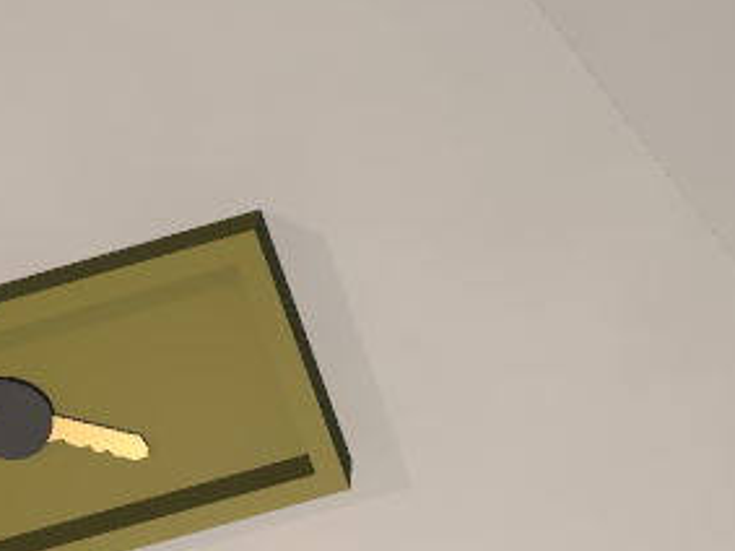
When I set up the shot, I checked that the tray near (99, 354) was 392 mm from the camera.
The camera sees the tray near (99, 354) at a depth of 392 mm.
